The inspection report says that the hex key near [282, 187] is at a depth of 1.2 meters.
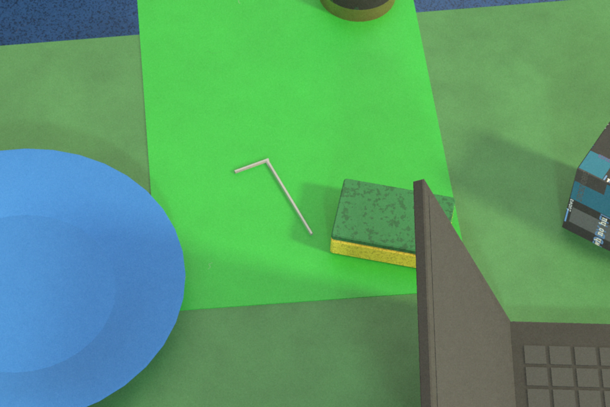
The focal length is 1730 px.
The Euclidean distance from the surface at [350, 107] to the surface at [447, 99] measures 0.07 meters.
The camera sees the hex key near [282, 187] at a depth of 1.2 meters.
